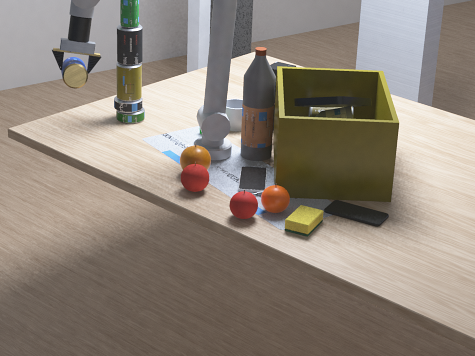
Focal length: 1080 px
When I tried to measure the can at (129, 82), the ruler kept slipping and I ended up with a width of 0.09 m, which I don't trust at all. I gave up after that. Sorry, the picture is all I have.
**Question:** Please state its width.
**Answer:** 0.07 m

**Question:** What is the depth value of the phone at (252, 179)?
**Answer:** 2.86 m

